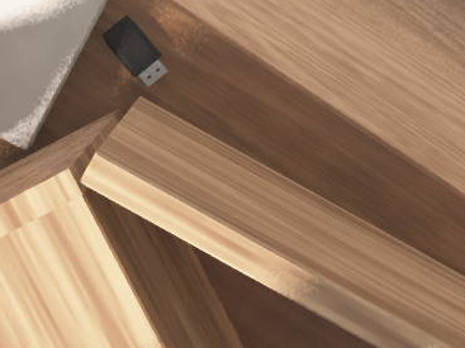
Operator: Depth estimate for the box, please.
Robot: 123 centimetres
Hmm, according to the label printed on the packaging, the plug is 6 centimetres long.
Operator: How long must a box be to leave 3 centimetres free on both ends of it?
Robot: 12 centimetres
